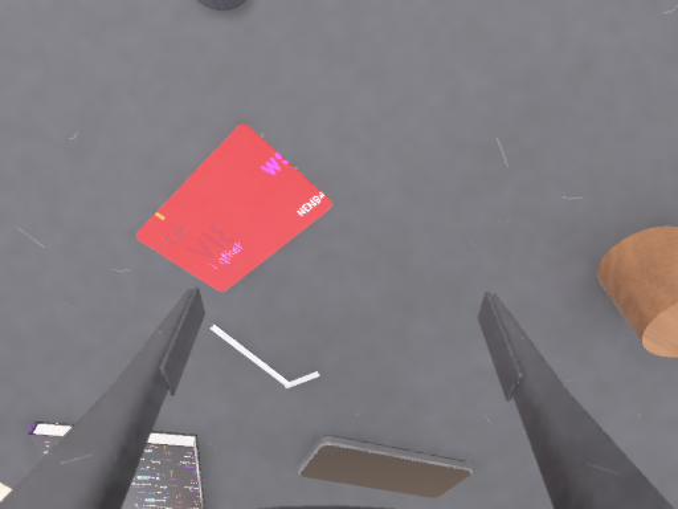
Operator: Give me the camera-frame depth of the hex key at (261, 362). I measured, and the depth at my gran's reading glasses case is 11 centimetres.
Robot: 26.7 centimetres
